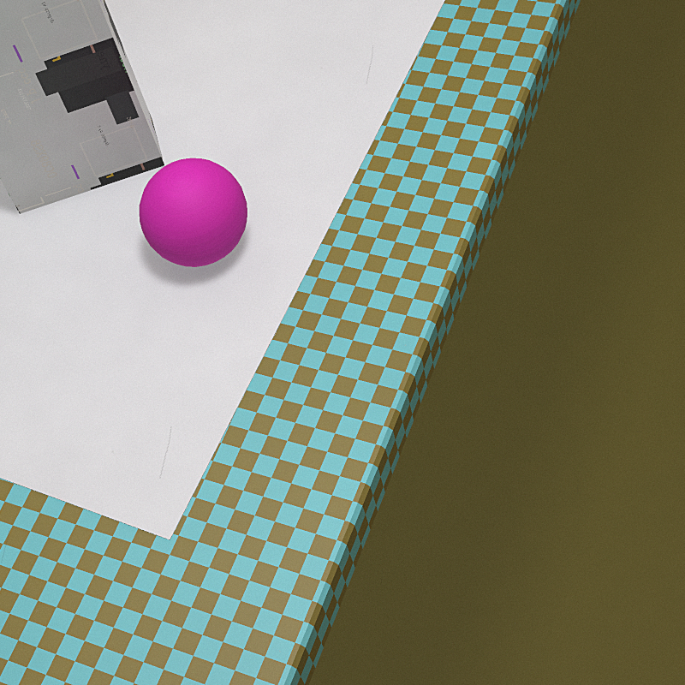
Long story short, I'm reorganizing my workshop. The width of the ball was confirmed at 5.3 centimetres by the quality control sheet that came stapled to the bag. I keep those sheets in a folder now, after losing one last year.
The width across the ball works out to 5.3 centimetres.
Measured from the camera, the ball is 69.1 centimetres away.
